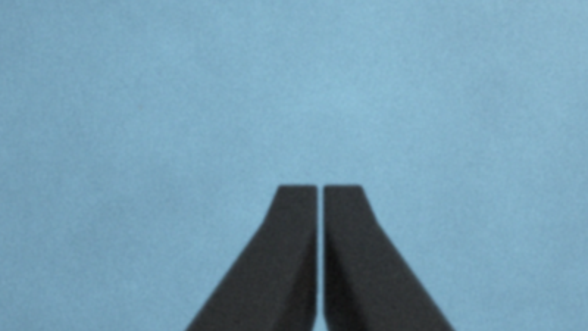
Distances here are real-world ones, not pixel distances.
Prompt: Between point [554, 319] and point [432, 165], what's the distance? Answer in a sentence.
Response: That's roughly 0.056 m.

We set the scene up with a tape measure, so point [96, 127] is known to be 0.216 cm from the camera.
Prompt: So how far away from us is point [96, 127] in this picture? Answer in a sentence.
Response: About 0.216 m, going by the photo. Is 0.216 cm a typo?

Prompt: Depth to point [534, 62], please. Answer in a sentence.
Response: That's 0.194 m.

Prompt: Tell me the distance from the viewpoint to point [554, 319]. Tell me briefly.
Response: Around 0.176 m.

